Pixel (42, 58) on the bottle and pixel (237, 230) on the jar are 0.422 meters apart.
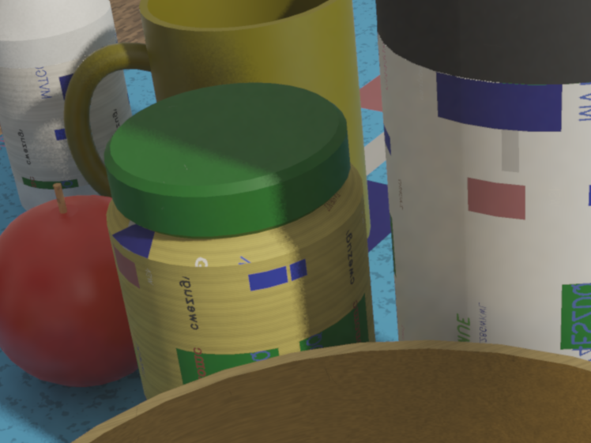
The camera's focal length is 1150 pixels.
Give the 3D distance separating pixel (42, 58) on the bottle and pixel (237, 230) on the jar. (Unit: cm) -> 42.2cm
